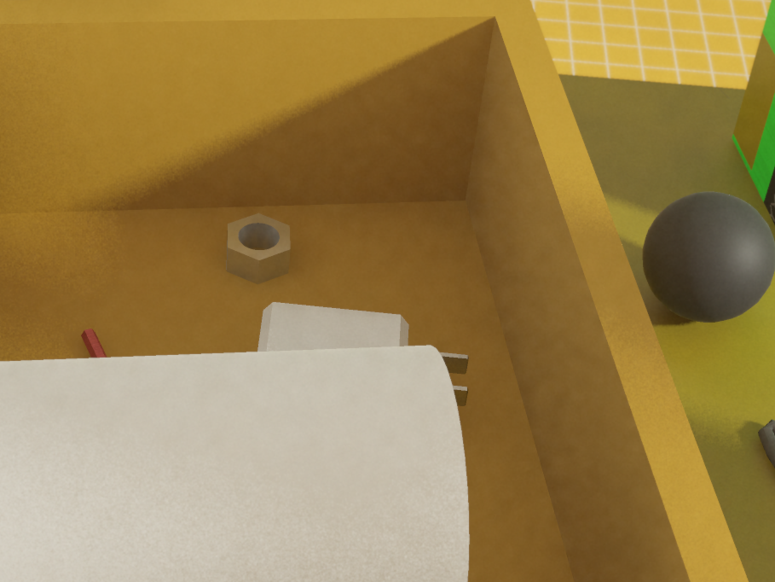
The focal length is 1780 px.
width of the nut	1.9 centimetres
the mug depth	36.5 centimetres
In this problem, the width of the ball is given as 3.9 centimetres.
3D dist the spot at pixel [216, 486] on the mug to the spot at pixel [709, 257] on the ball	21.7 centimetres
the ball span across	3.9 centimetres
